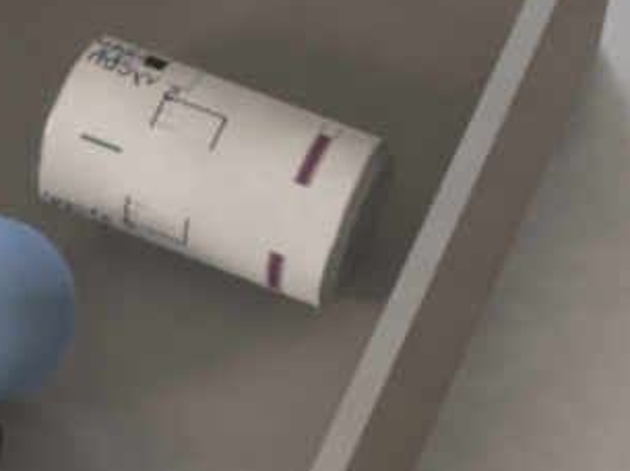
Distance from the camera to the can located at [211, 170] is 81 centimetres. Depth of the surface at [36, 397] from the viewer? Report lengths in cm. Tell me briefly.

The surface at [36, 397] has a depth from the camera of 83.2 centimetres.

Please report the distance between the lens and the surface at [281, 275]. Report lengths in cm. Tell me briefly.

The depth of the surface at [281, 275] is 81.6 centimetres.

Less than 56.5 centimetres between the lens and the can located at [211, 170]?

No.

